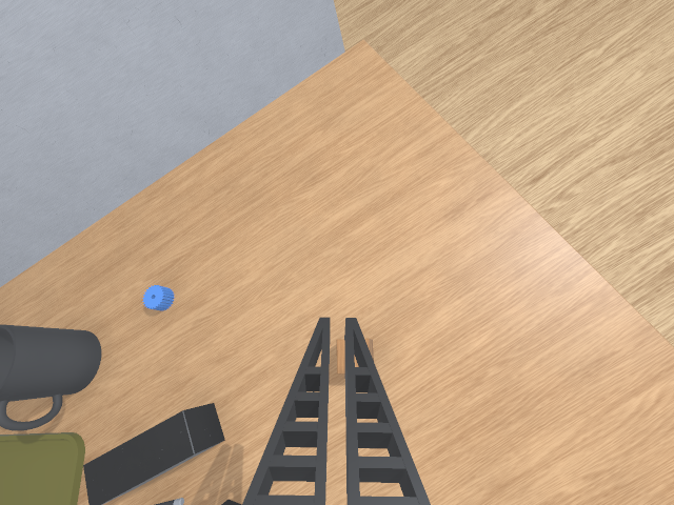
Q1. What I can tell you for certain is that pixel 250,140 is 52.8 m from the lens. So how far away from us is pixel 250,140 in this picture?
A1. It looks closer to 52.8 centimeters, so I'd double-check that 52.8 m.

